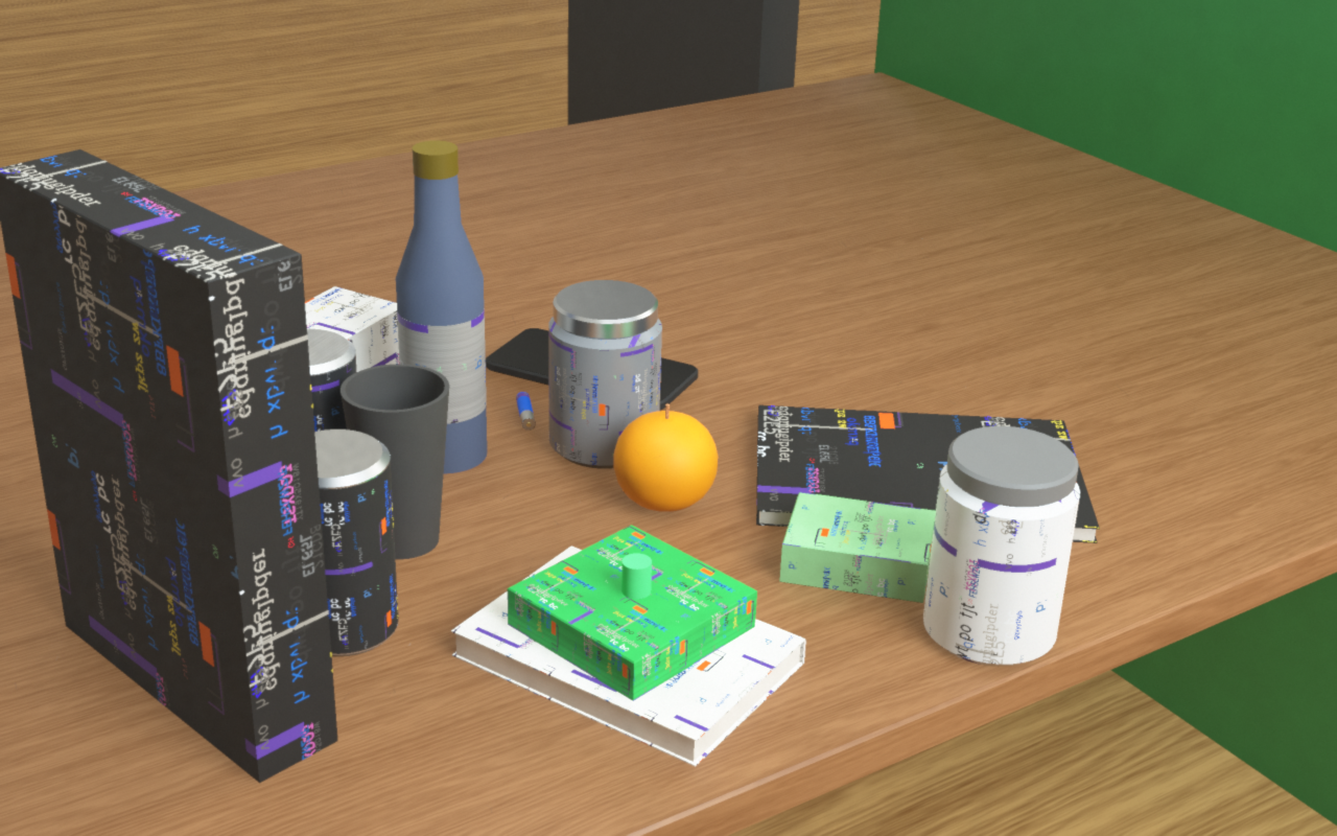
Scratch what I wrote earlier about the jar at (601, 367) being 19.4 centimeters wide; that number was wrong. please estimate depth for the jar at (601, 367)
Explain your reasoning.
Real size: about 7.8 cm
Opposite edges: (548, 374), (659, 374)
Size in the image = 659 - 548 = 111 px
Focal length: about 1700 px
Distance = focal length * real size / size in the image = 1700 * 7.8 / 111 = 119.5 cm
